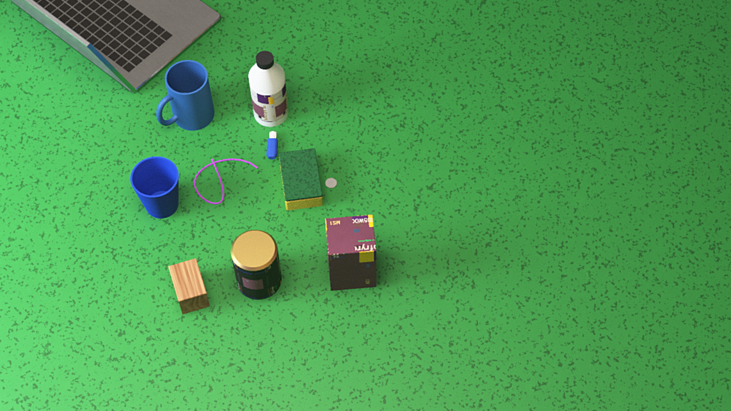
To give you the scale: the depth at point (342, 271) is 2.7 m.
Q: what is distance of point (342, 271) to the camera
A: 2.7 m.
